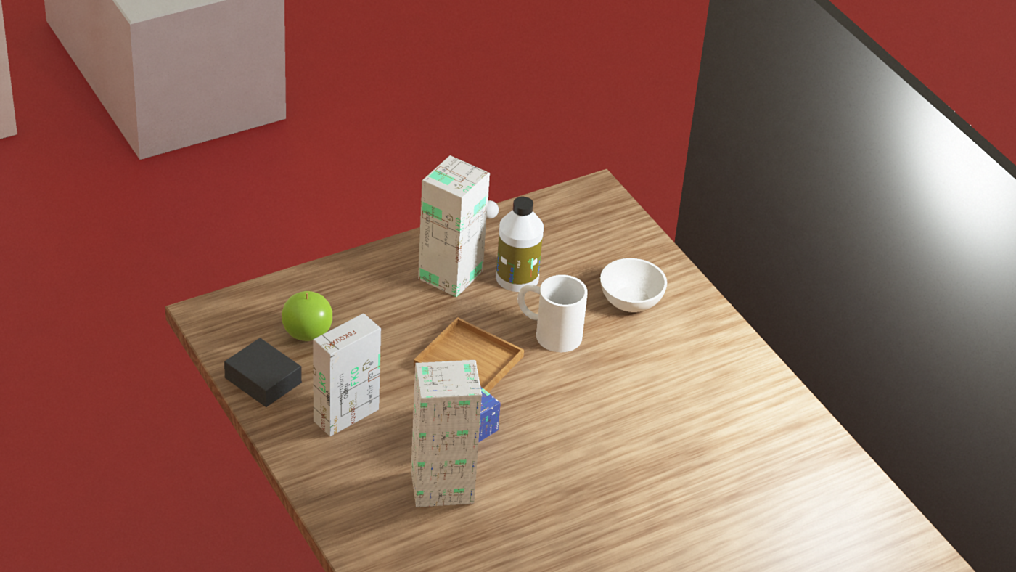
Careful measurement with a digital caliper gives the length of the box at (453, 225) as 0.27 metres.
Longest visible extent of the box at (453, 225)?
0.27 metres
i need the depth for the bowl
4.15 metres
